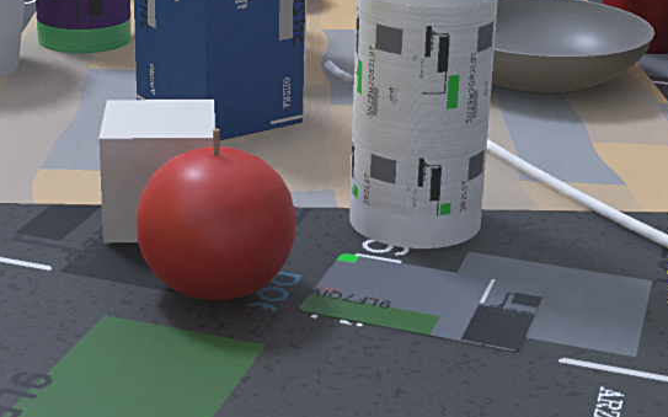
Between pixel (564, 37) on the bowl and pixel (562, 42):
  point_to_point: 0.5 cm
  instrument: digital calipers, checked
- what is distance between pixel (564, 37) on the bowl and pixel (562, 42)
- 0.5 cm
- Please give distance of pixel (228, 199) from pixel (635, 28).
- 49.6 cm
